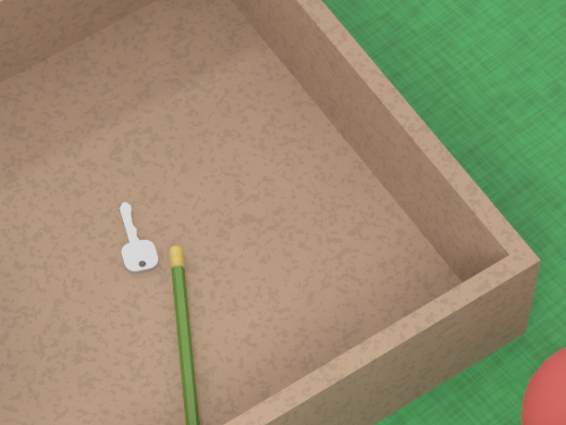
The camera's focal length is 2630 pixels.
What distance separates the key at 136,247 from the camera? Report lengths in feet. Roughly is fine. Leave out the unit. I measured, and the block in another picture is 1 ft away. 5
